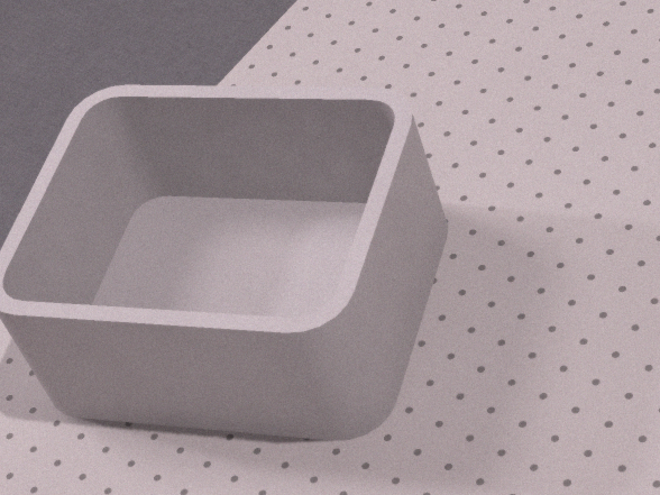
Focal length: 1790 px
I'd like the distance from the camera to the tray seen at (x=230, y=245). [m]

0.49 metres

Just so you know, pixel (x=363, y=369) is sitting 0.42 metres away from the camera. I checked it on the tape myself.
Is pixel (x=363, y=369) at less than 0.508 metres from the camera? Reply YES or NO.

YES

